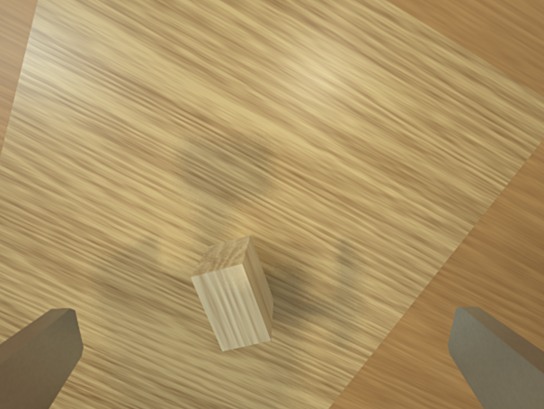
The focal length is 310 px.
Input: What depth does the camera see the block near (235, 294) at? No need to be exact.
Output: The block near (235, 294) is at a depth of 0.18 m.
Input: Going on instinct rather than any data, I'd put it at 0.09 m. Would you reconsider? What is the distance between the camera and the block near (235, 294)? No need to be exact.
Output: The block near (235, 294) is at a depth of 0.18 m.
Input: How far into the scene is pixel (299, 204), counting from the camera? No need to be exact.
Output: Seen from the camera, pixel (299, 204) lies at a depth of 0.2 m.
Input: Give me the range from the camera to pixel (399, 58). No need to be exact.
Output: Pixel (399, 58) sits 0.18 m from the camera.
